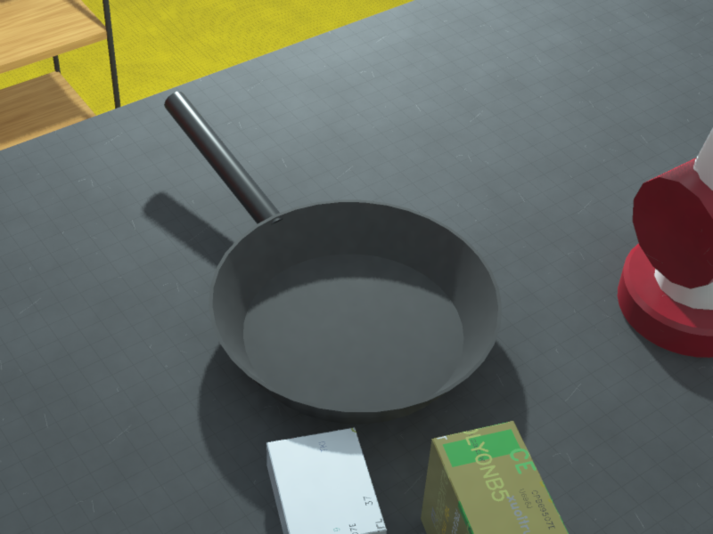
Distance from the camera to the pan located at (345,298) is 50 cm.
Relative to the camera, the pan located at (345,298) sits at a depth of 50 cm.
